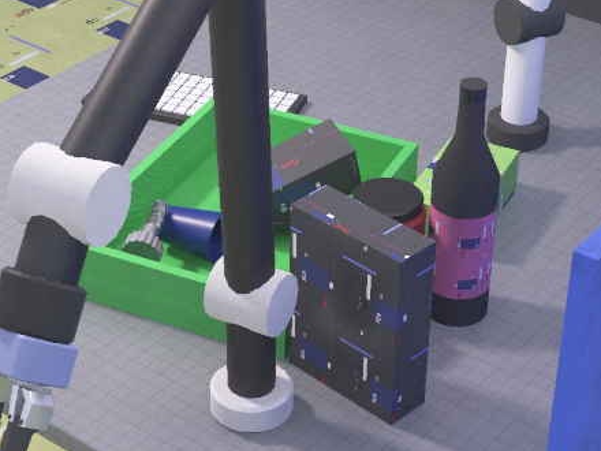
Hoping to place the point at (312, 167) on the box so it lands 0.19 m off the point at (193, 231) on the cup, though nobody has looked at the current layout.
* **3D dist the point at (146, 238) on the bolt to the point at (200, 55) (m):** 0.64
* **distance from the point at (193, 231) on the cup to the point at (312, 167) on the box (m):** 0.17
